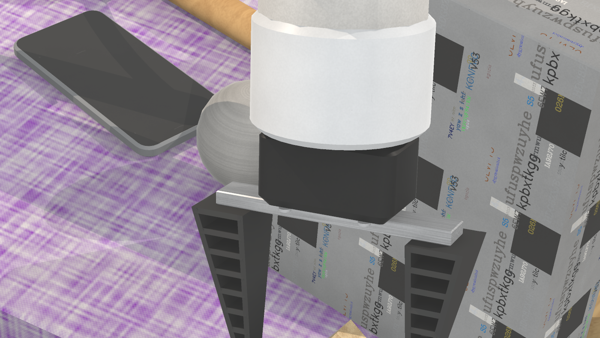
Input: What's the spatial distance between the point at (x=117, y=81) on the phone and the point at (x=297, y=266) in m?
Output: 0.206 metres.
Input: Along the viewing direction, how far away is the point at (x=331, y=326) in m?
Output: 0.74 metres.
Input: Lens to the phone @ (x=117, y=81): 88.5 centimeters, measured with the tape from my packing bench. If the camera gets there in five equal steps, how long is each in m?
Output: 0.177 metres.
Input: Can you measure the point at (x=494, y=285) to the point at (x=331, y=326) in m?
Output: 0.116 metres.
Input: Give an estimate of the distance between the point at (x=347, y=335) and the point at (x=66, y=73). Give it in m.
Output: 0.371 metres.
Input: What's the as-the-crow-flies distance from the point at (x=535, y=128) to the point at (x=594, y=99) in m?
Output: 0.035 metres.
